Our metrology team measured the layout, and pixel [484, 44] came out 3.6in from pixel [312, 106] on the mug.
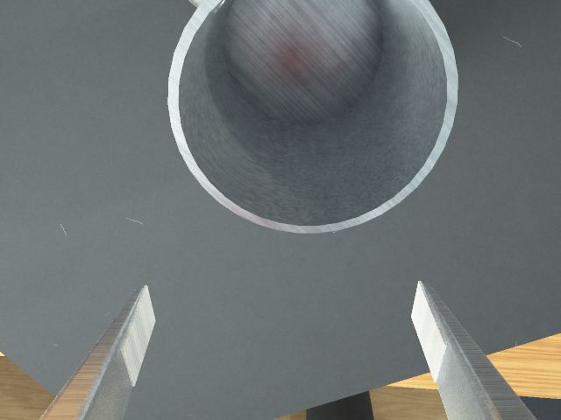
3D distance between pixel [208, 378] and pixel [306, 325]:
3.9in
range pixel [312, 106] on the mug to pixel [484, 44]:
3.6in
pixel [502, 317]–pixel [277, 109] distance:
8.9in
